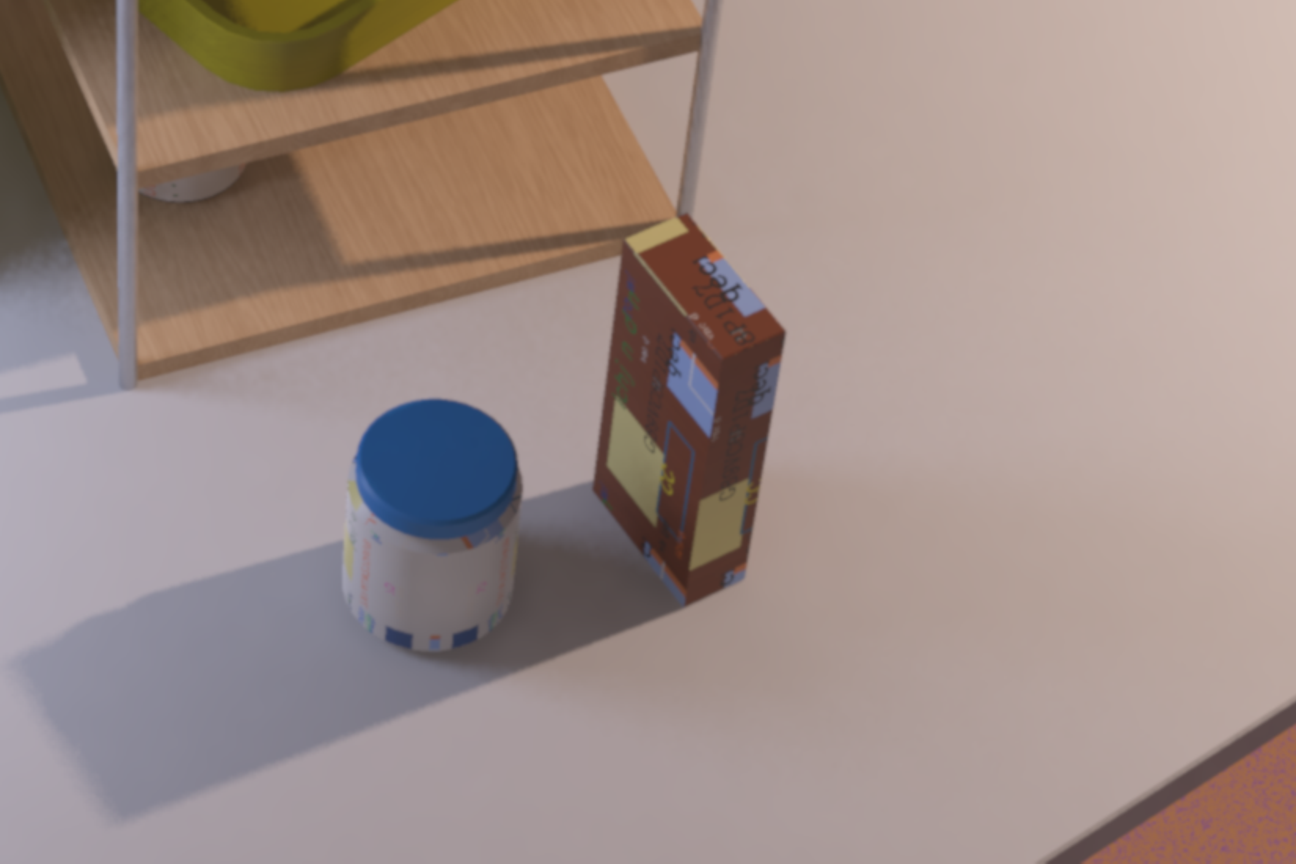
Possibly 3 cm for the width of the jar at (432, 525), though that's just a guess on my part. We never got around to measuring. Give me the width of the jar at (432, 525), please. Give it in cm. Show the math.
Distance from the camera ≈ 215.0 cm
Opposite edges: (346, 519), (517, 530)
Size in pixels = √((517 - 346)² + (530 - 519)²) = 171 px
Focal length ≈ 4380 px
Physical size = distance from the camera × size in pixels / focal length = 215.0 × 171 / 4380 = 8.4 cm
